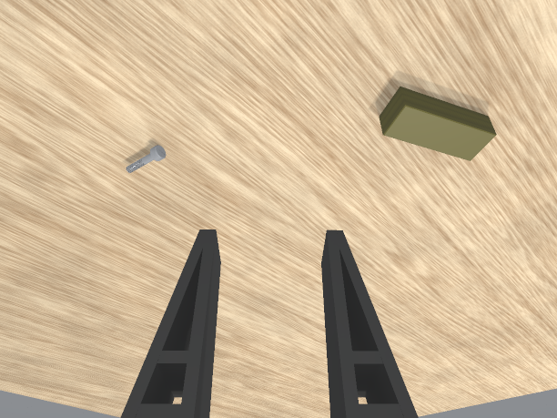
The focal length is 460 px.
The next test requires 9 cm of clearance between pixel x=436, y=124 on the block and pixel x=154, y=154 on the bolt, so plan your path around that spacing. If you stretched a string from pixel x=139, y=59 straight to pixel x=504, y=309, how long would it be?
35 cm
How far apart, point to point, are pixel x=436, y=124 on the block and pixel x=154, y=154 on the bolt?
14 cm
